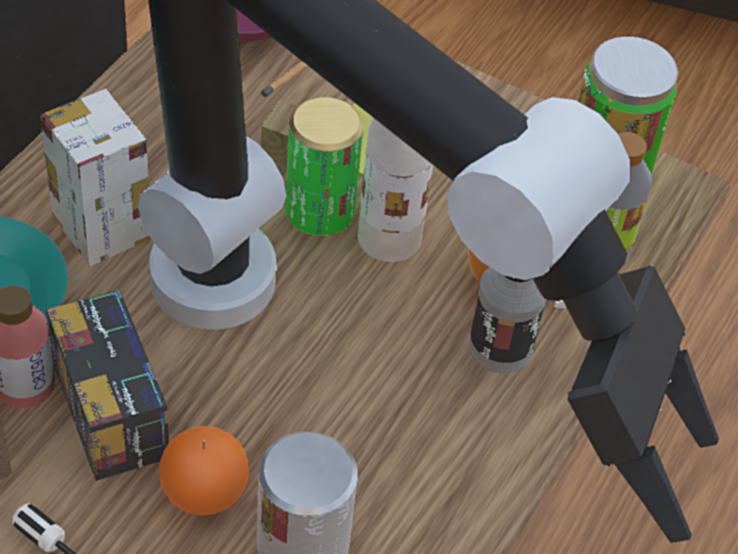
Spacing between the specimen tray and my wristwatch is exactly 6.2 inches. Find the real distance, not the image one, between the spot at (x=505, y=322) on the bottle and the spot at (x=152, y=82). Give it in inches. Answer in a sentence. It comes to 18.8 inches.
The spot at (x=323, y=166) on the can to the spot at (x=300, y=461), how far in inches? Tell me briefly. Somewhere around 12.4 inches.
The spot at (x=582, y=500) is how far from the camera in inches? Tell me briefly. Approximately 92.2 inches.
